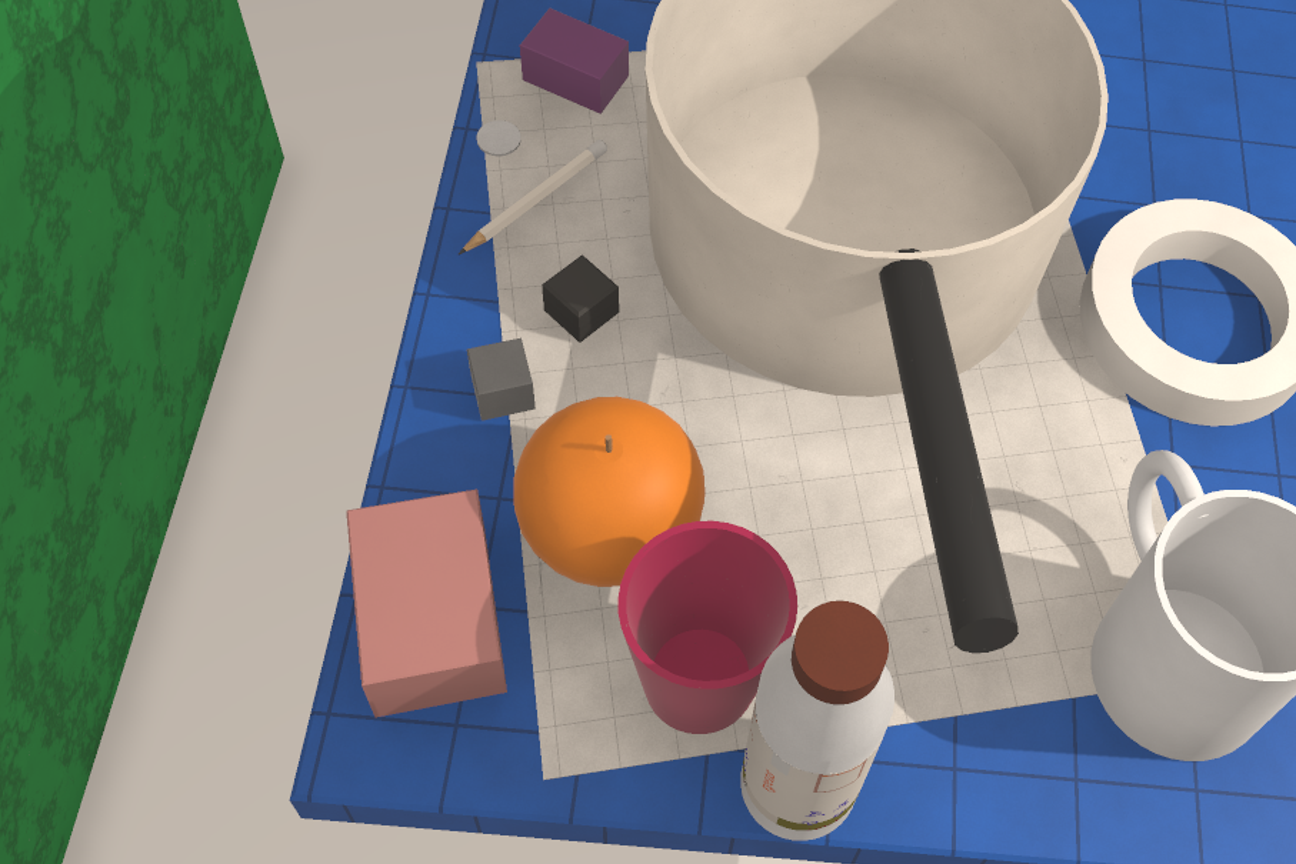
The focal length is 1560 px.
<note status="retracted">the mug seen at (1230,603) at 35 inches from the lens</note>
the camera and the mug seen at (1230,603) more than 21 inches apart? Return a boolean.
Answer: true
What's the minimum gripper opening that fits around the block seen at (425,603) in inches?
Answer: ~2 inches
